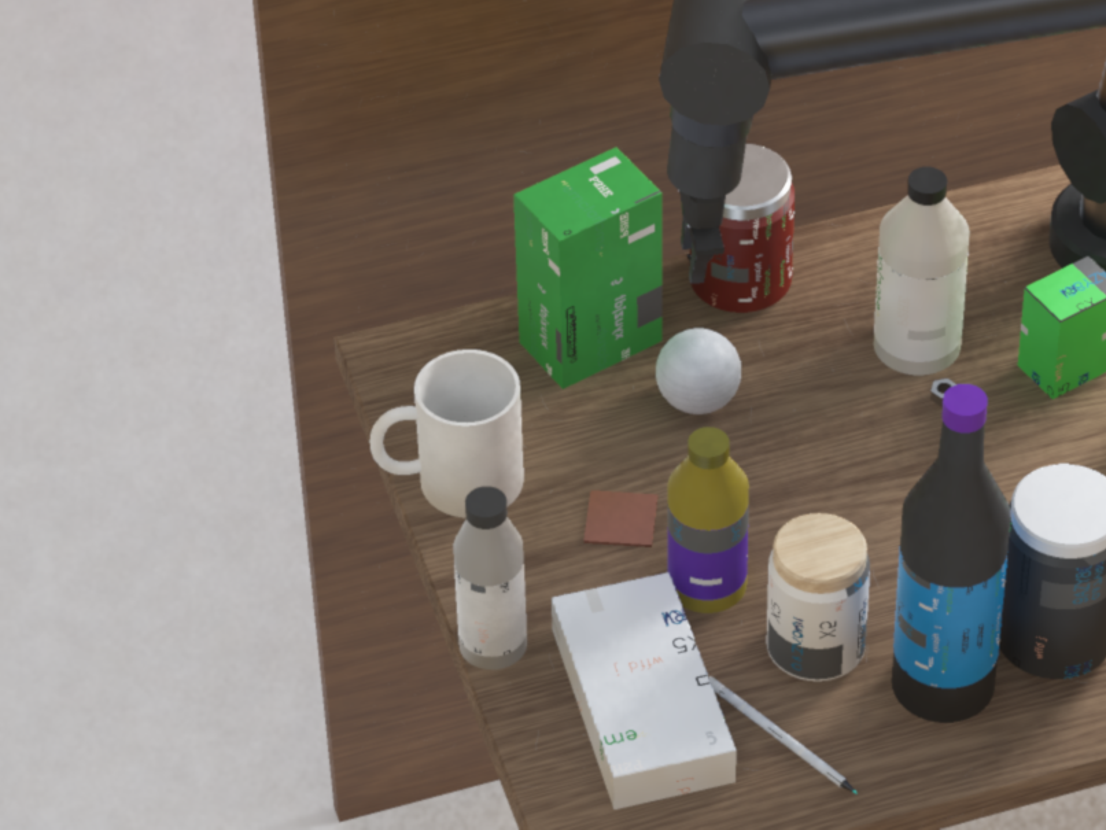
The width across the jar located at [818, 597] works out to 0.07 meters.
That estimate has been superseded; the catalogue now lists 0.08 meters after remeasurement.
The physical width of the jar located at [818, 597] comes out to 0.08 meters.
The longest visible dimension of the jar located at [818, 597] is 0.14 meters.
